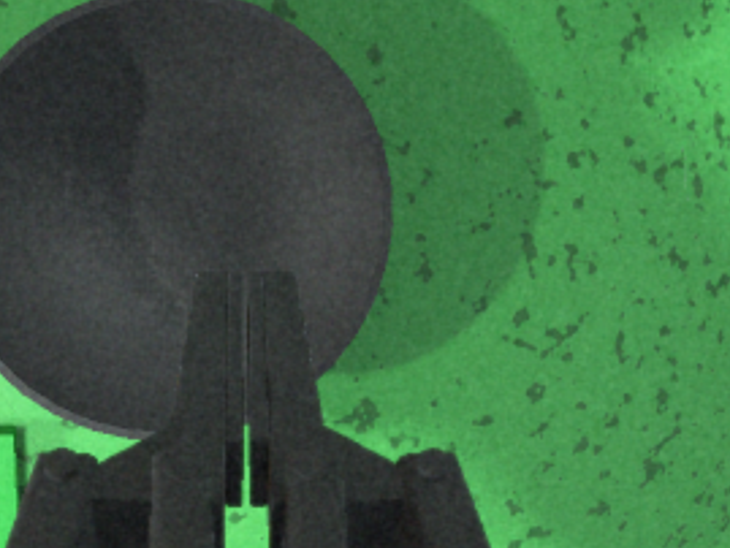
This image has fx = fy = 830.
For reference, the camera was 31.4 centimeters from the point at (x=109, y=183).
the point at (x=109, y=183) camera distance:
31.4 centimeters
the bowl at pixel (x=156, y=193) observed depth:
32.1 centimeters
